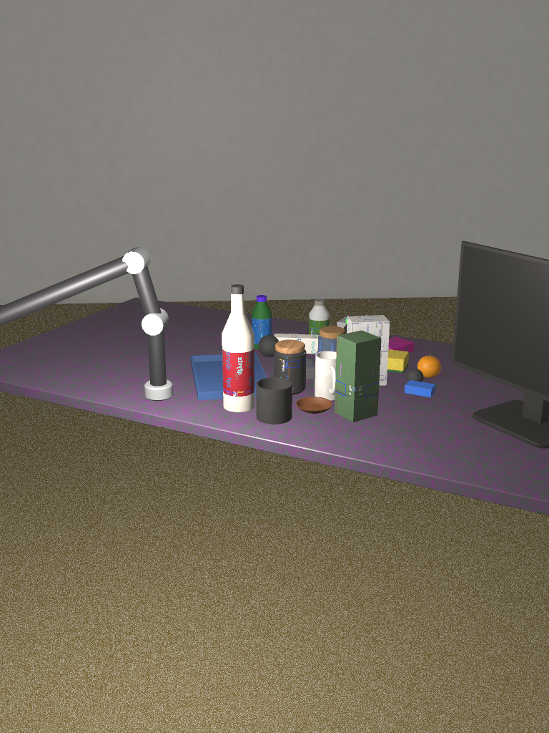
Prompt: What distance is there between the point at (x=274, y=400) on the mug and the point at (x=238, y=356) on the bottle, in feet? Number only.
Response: 0.4

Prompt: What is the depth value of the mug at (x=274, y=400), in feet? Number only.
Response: 6.1

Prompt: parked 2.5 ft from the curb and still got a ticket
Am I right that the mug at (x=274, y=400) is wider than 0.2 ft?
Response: Yep

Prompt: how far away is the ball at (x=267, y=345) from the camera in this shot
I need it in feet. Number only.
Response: 7.5

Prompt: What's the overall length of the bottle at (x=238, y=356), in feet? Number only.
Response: 1

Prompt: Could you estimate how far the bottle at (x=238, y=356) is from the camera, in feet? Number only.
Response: 6.2

